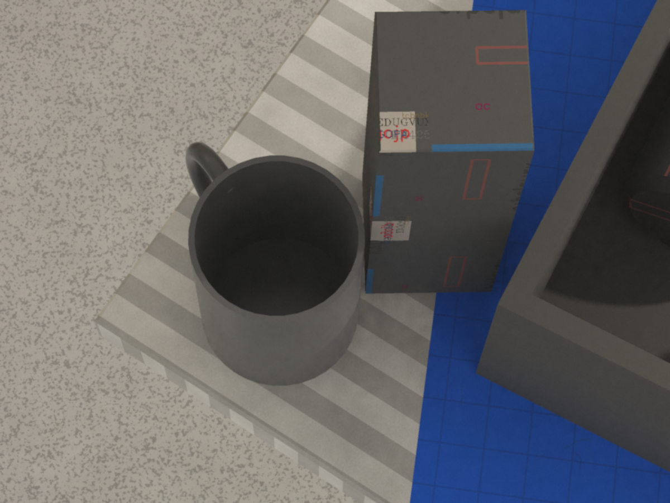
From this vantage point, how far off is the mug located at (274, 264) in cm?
98.8 cm
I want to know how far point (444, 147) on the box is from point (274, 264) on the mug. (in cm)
21.1 cm
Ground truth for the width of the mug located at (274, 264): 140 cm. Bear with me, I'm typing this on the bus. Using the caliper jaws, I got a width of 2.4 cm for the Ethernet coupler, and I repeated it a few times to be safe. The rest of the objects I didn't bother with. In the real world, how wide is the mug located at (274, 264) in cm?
Roughly 8 cm. The 140 cm figure must have the wrong number or unit.
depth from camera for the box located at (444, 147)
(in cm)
80 cm
